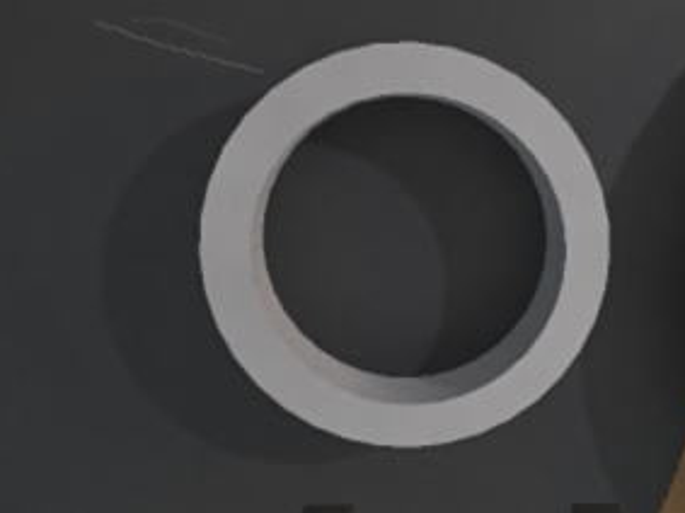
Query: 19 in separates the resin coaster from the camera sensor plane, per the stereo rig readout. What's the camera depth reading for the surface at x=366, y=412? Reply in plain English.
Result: About 8 in from the camera.
